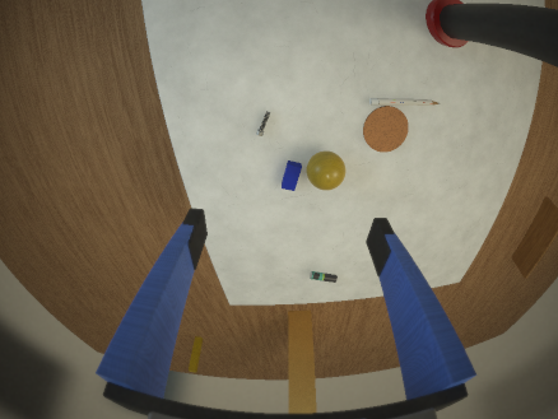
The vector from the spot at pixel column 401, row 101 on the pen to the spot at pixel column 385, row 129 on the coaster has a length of 5.9 cm.
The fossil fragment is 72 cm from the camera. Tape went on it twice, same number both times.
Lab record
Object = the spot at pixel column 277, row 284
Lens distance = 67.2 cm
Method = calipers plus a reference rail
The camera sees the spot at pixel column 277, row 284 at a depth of 67.2 cm.
